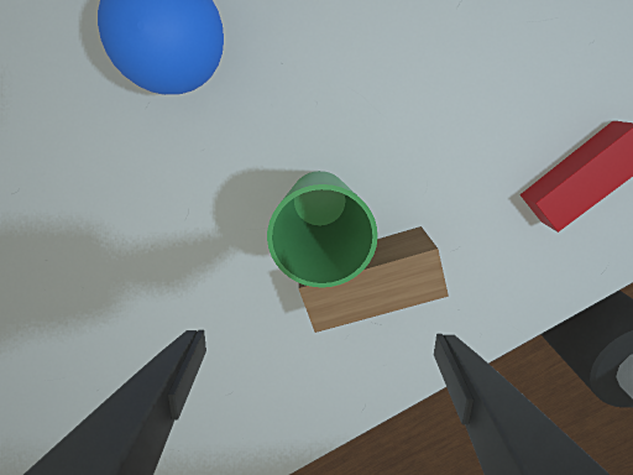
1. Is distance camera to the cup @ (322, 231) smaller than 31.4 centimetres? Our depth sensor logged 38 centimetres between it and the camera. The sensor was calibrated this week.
No
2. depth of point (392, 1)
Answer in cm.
32.8 centimetres from the camera.
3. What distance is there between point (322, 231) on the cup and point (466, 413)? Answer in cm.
I get 25.1 centimetres.
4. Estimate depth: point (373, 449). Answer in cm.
That's 171 centimetres.
